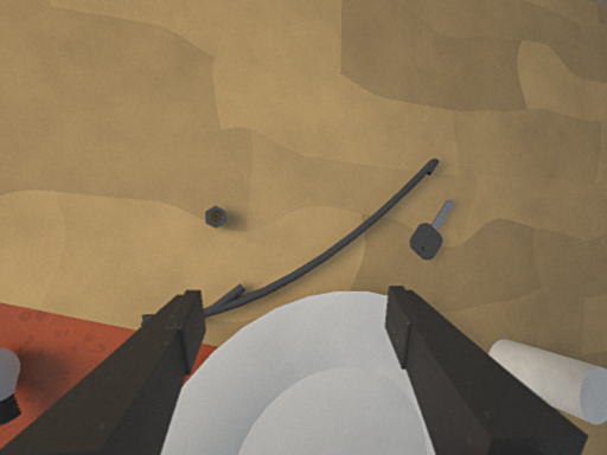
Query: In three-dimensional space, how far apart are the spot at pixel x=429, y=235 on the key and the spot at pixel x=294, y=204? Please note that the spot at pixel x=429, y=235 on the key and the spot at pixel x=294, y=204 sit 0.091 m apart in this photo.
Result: 0.091 m
